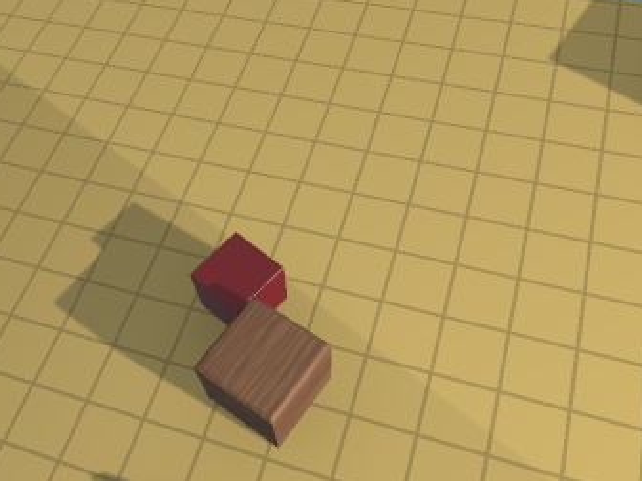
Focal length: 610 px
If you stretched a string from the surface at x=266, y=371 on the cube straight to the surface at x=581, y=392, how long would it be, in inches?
4.9 in
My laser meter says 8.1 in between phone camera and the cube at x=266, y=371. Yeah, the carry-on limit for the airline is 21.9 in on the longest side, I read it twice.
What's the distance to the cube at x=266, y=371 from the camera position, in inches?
8.1 in
